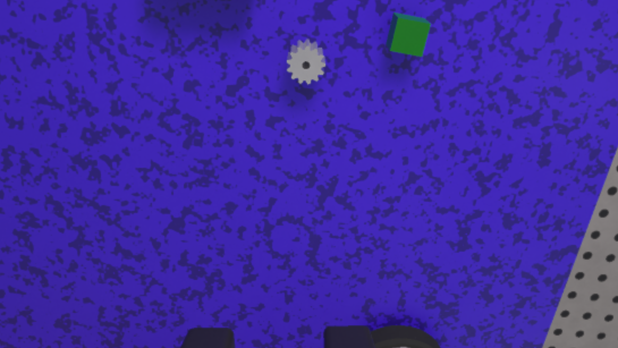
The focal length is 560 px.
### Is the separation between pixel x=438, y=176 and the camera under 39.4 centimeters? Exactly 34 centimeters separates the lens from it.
Yes

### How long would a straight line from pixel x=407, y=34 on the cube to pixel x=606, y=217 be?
89.5 centimeters

